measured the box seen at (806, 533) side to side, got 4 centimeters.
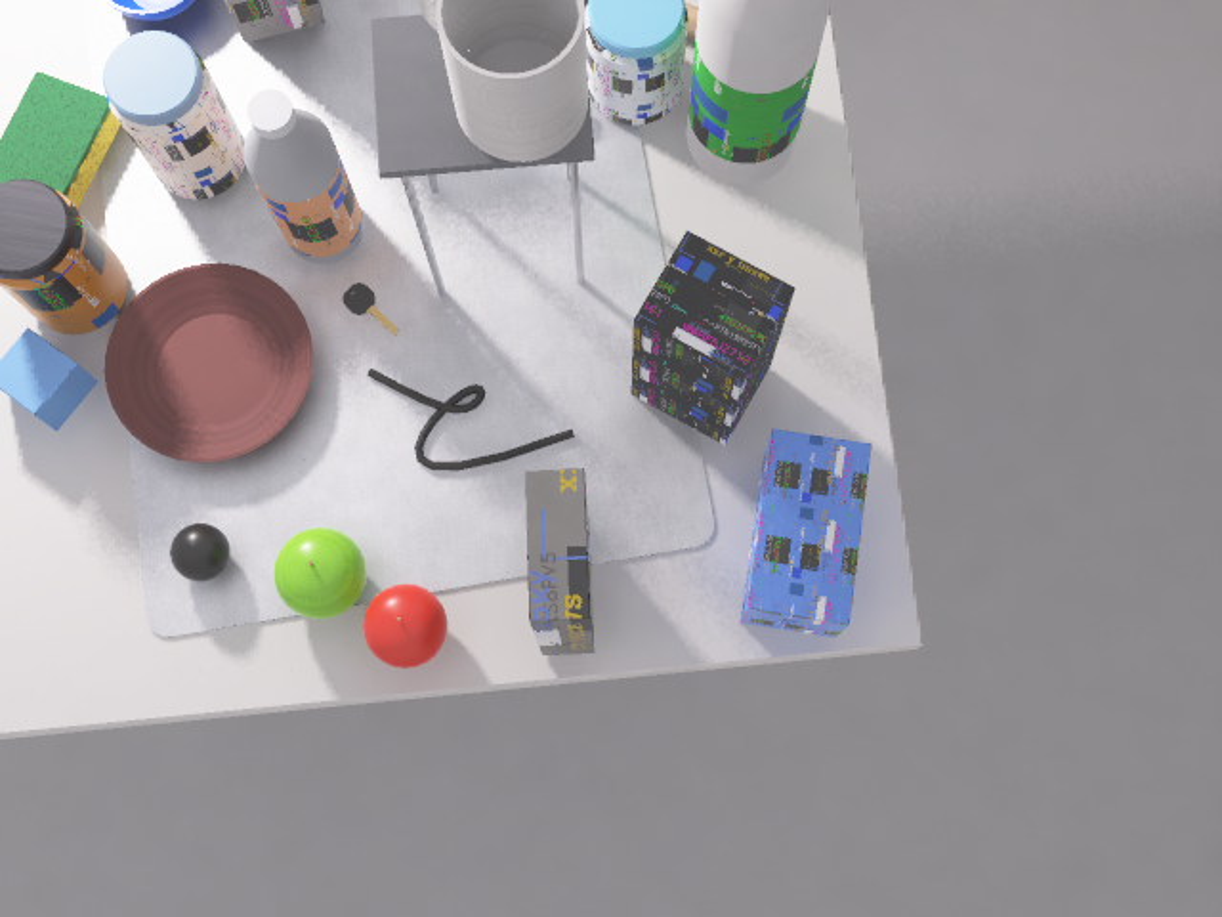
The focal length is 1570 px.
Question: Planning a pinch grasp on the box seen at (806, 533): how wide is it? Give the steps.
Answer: Actual size = 4.0 cm (as stated)
There's nothing to calculate: the width is 4.0 cm.
